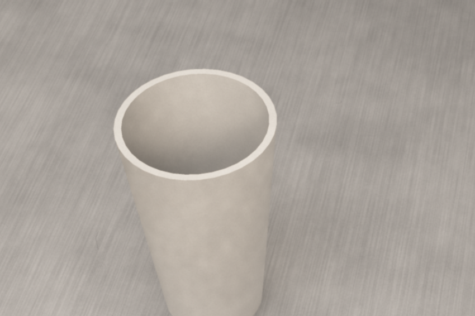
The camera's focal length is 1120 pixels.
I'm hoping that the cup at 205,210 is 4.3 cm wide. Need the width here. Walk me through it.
Distance ≈ 46.4 cm
Opposite edges: (140, 220), (272, 179)
Size in pixels = √((272 - 140)² + (220 - 179)²) = 138 px
Physical size = distance · size in pixels / focal length = 46.4 · 138 / 1120 = 5.7 cm
